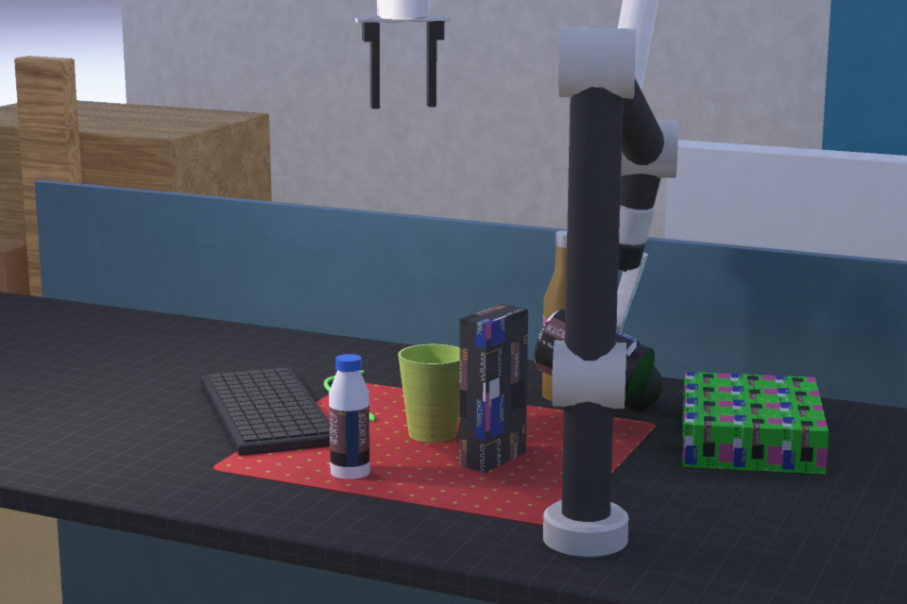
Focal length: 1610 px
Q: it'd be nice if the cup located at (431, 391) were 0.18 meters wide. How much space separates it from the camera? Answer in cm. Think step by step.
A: True size ≈ 6.9 cm
Edges: (403, 393), (458, 393)
Apparent size = 458 - 403 = 55 px
Depth = focal length × true size / apparent size = 1610 × 6.9 / 55 = 202.0 cm
